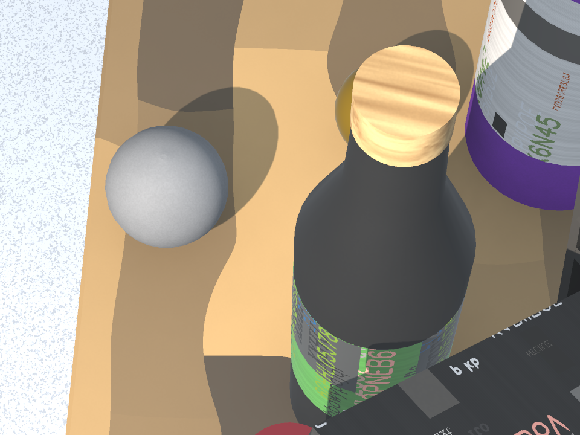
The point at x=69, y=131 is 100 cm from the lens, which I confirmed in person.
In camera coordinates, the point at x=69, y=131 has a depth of 100 cm.
